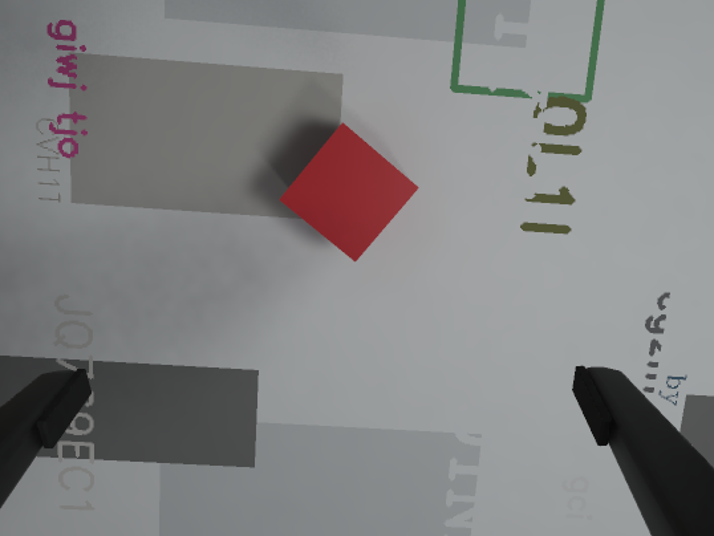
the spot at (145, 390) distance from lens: 260 mm
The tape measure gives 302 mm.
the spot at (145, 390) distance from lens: 302 mm
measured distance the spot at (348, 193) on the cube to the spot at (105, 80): 128 mm
